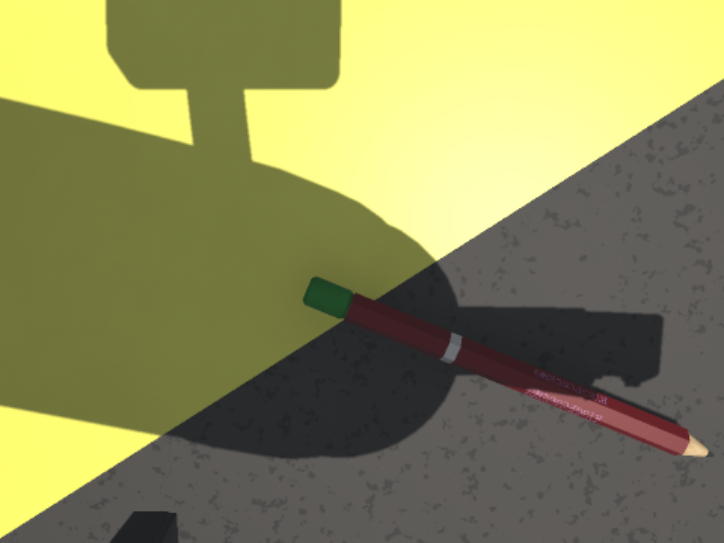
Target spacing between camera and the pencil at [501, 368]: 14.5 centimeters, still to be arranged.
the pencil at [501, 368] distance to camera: 19.5 centimeters
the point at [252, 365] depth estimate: 20.6 centimeters
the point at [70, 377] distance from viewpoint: 20.9 centimeters
